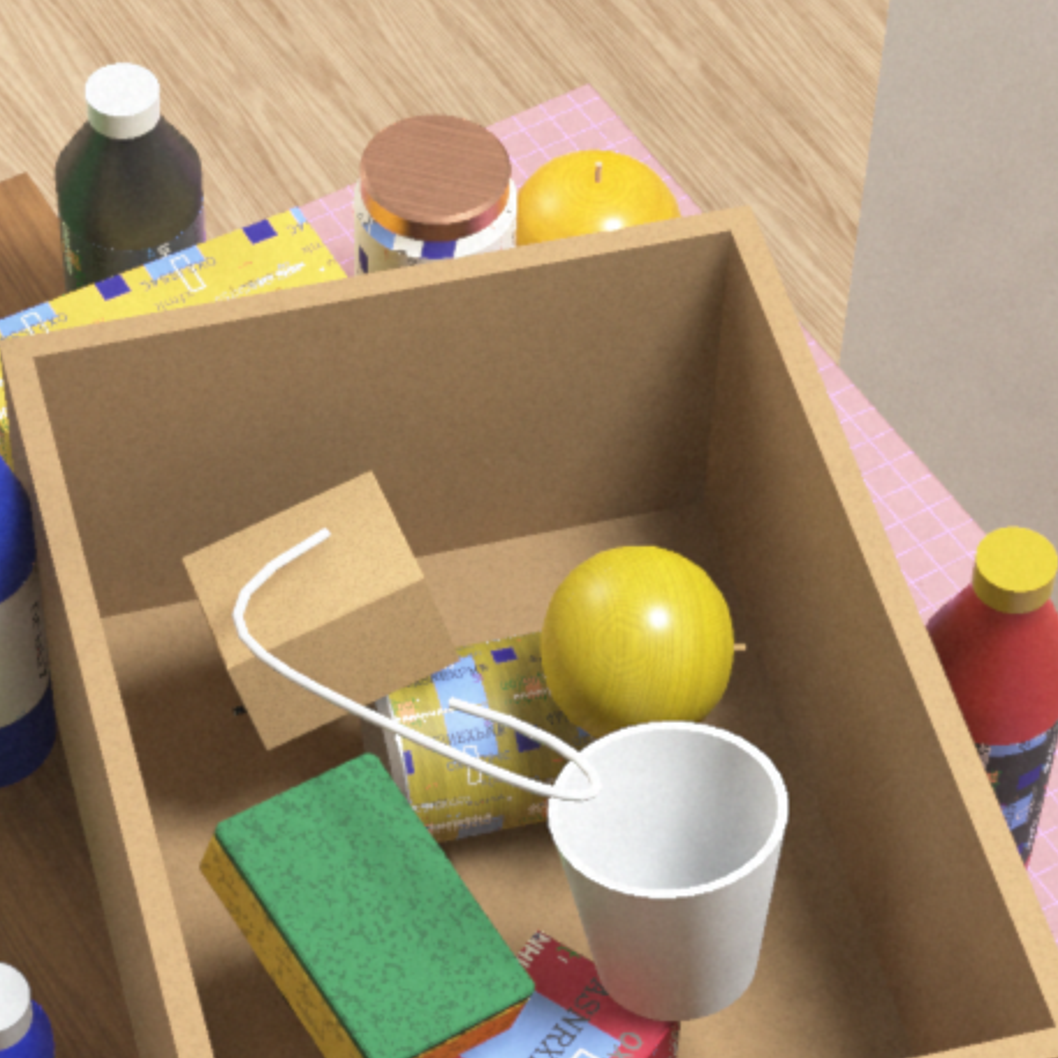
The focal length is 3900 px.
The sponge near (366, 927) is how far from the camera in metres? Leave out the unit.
1.39
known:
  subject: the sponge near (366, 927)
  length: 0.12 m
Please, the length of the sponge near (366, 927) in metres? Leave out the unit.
0.12
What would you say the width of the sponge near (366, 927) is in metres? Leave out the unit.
0.08
